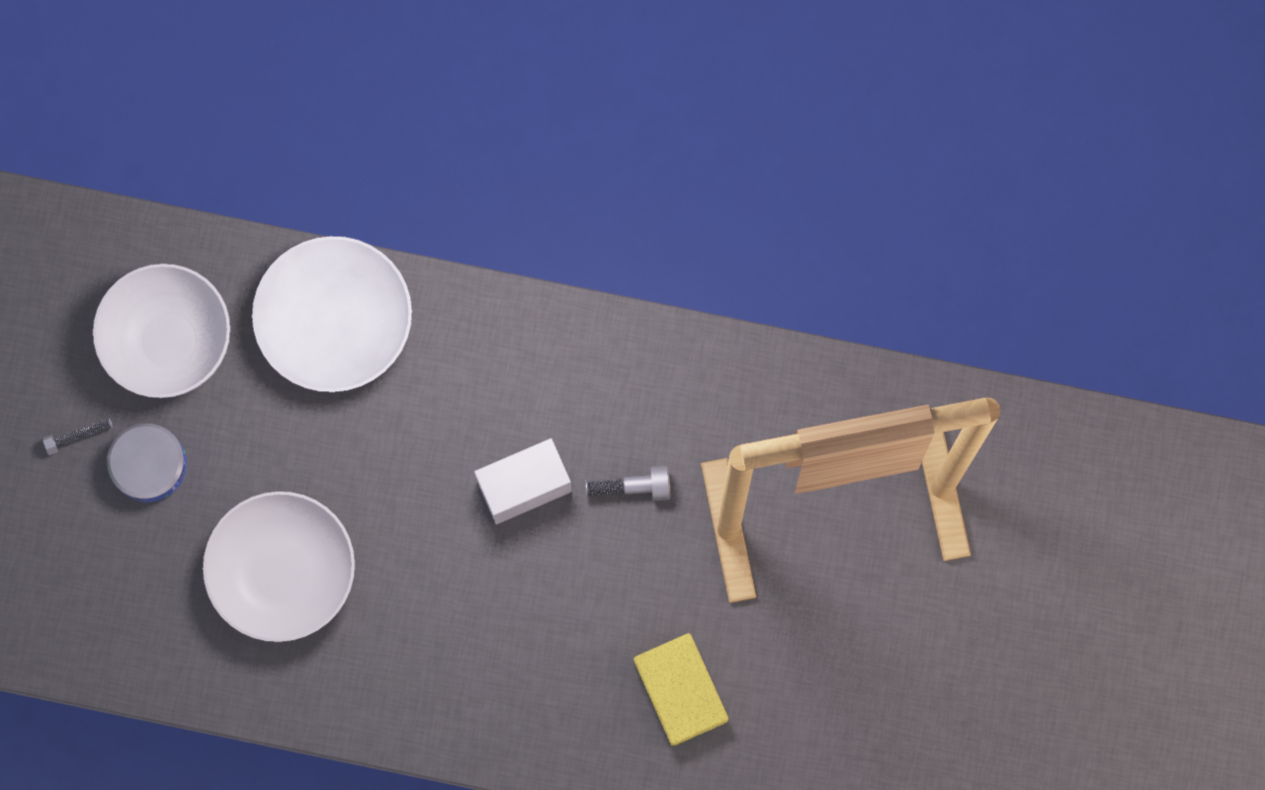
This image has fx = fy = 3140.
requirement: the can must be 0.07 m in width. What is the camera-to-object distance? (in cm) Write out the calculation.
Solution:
True span ≈ 8.9 cm
Edge pixels: (119, 434), (175, 490)
Apparent span = √((175 − 119)² + (490 − 434)²) = 79 px
Distance from the camera = focal length × true span / apparent span = 3140 × 8.9 / 79 = 353.7 cm
